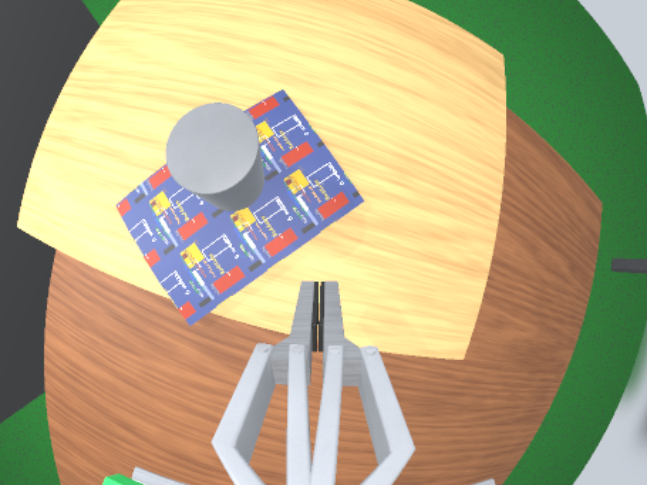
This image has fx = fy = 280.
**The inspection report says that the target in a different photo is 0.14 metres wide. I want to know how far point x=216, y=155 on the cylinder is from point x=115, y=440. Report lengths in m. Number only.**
0.333

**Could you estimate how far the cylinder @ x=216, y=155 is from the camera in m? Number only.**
0.127

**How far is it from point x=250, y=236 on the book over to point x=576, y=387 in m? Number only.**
2.518

